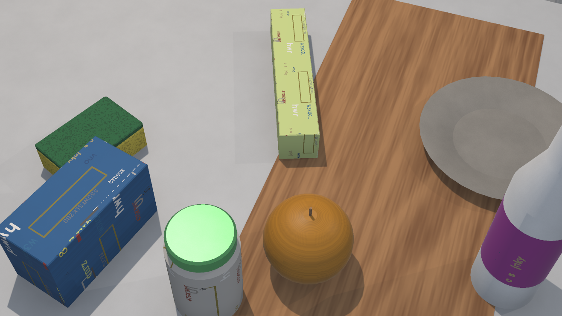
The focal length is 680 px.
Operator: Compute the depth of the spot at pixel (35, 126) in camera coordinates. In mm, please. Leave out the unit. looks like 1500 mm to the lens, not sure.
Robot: 753
